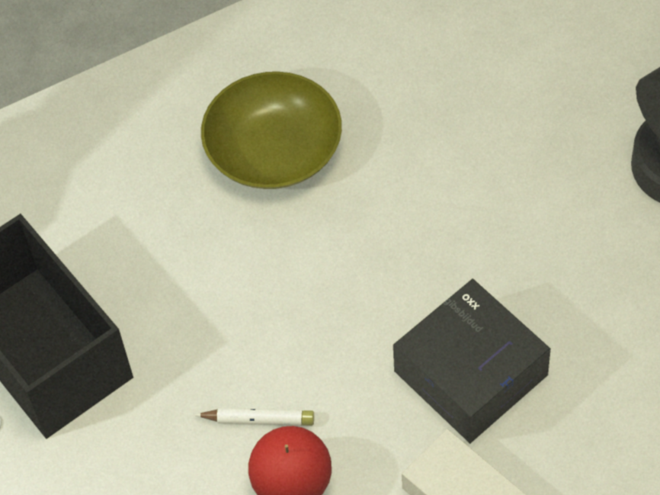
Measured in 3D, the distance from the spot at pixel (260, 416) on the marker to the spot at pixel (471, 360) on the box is 0.18 m.
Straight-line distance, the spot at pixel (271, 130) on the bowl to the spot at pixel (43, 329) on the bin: 0.27 m.
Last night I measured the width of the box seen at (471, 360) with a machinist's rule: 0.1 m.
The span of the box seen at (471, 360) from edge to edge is 0.1 m.
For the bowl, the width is 0.12 m.
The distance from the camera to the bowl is 1.66 m.
